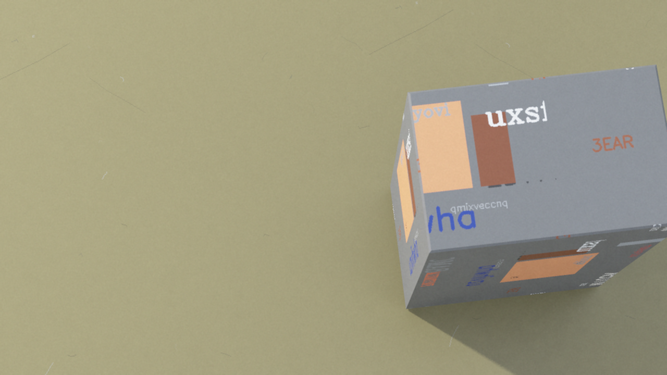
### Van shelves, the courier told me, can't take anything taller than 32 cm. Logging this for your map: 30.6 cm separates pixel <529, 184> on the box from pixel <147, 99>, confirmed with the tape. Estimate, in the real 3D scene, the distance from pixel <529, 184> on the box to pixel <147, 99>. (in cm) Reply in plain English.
From pixel <529, 184> on the box to pixel <147, 99> it is 30.6 cm.

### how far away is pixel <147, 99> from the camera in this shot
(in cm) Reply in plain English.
The camera is separated from pixel <147, 99> by 81.1 cm.

